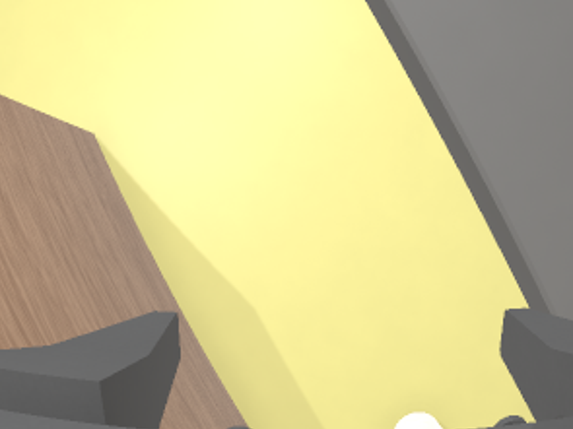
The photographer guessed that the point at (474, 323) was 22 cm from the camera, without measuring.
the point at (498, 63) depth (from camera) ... 24 cm
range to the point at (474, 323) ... 107 cm
